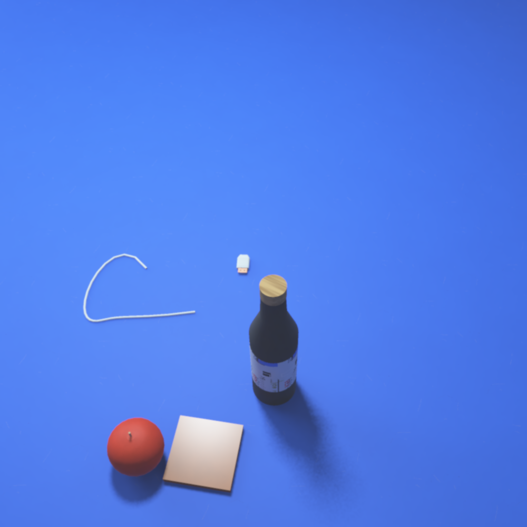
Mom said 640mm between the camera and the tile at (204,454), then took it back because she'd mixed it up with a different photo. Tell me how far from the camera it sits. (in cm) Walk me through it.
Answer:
True span ≈ 8.5 cm
Edge pixels: (171, 447), (236, 459)
Span in pixels = √((236 − 171)² + (459 − 447)²) = 66 px
Focal length ≈ 600 px
Distance = focal length × true span / span in pixels = 600 × 8.5 / 66 = 77.3 cm
